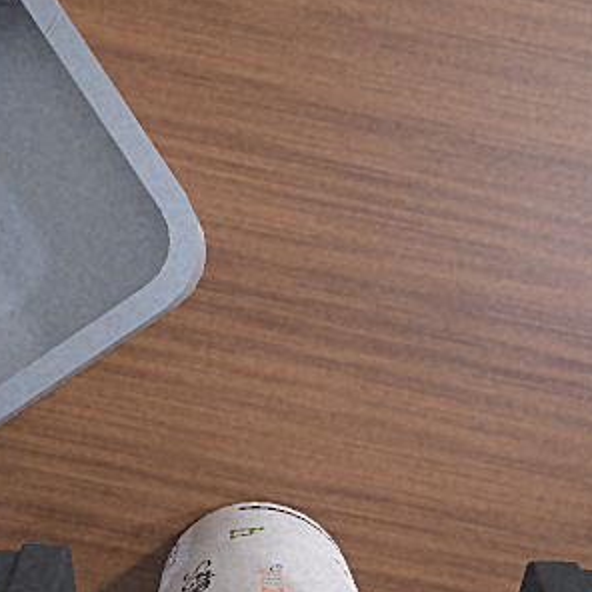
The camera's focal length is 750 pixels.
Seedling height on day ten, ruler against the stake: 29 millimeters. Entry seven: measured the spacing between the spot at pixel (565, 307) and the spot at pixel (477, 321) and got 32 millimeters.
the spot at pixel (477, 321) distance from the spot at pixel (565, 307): 32 millimeters.
